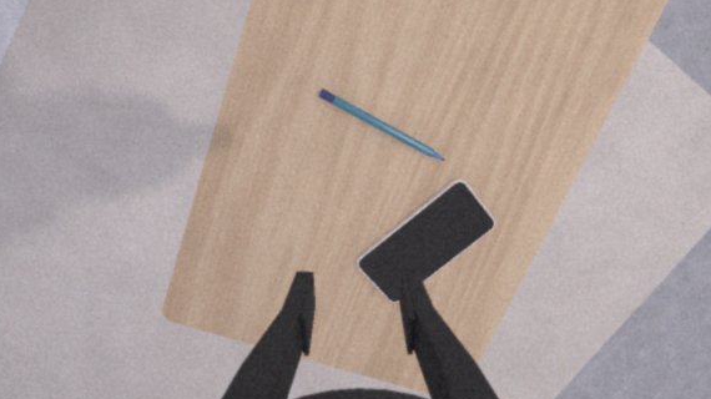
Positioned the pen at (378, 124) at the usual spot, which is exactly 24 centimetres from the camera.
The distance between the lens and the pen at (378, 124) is 24 centimetres.
